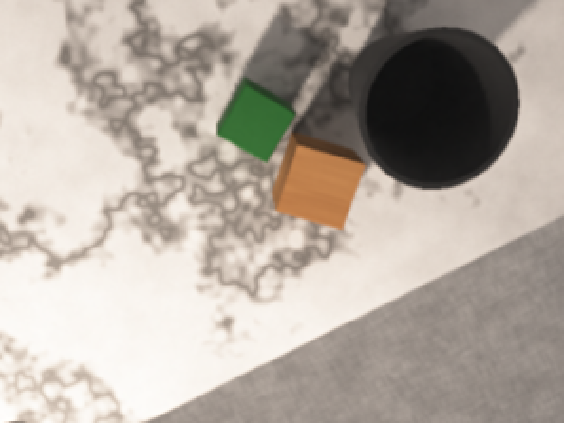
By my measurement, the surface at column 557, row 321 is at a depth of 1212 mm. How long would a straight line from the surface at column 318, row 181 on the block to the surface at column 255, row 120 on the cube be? It comes to 45 mm.
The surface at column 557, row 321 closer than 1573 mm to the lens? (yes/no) Yes
